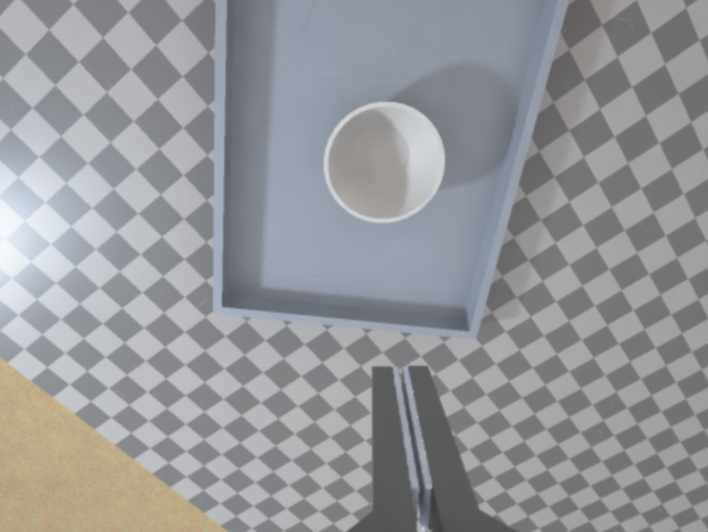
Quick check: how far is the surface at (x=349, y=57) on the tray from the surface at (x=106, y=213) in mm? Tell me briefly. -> The distance is about 240 millimetres.
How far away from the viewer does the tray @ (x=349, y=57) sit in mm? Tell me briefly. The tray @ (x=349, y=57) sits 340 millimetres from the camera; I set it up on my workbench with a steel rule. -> The depth is 340 millimetres.
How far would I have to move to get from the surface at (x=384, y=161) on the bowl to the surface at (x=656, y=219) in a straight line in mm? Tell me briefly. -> I get 246 millimetres.
